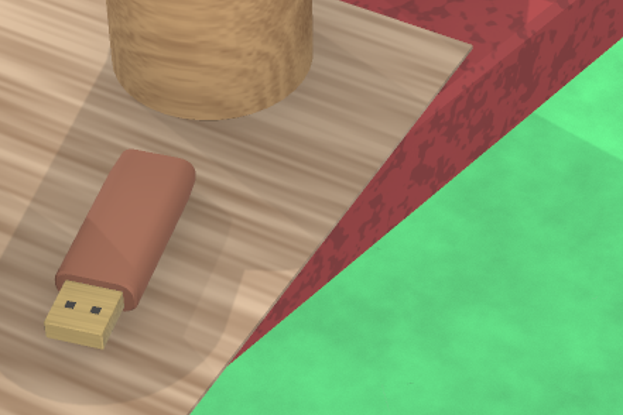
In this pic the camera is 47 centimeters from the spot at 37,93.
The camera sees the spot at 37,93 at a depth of 47 centimeters.
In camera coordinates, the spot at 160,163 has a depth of 44 centimeters.
